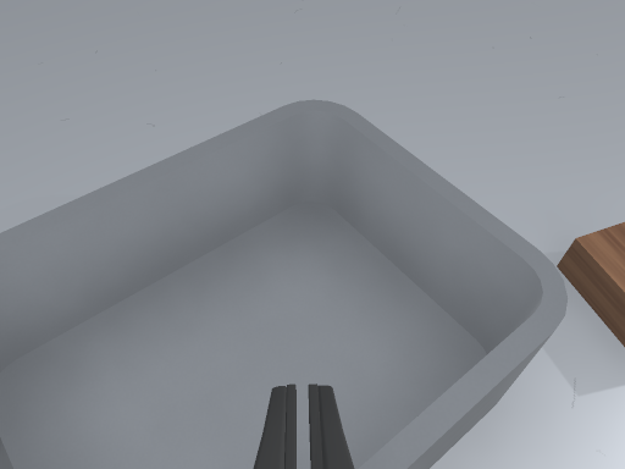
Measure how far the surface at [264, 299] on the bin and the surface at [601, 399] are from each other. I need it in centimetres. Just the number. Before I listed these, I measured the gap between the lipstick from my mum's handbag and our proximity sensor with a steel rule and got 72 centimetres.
13.1
